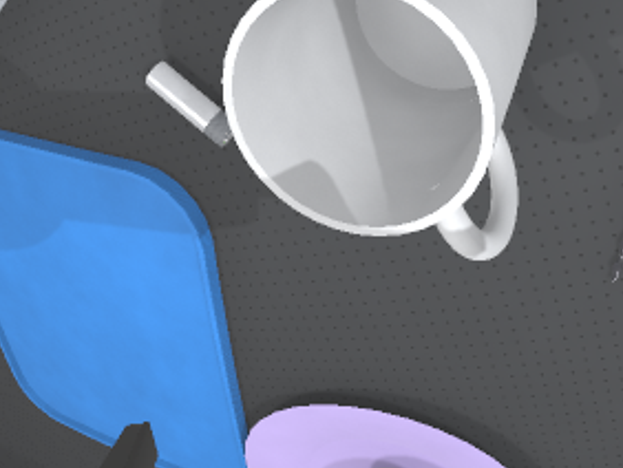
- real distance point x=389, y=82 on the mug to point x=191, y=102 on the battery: 10.2 centimeters.
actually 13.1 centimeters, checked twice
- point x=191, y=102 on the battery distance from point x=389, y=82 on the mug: 13.1 centimeters.
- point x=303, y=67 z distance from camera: 28.5 centimeters.
